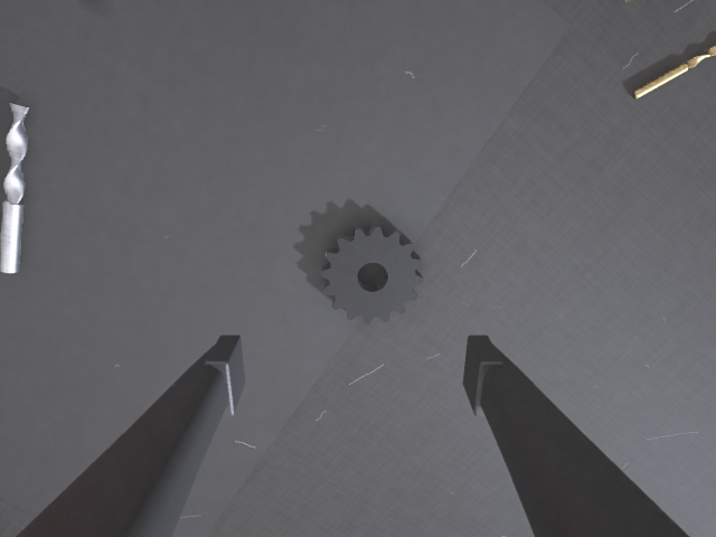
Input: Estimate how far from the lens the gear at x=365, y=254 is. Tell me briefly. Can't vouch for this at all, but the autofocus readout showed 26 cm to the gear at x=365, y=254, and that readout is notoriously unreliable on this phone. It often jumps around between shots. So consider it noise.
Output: Maybe 20.1 cm.
